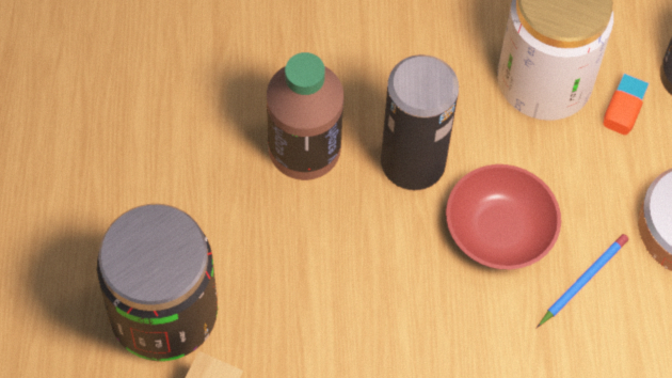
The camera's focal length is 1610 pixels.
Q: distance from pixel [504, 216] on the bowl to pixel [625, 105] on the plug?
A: Estimated: 0.14 metres.
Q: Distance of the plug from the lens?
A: Maybe 1.32 metres.
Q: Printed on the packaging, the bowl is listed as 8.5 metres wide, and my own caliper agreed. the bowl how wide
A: 8.5 metres can't be right. It looks like about 0.09 metres.
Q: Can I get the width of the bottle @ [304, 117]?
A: It measures about 0.06 metres.
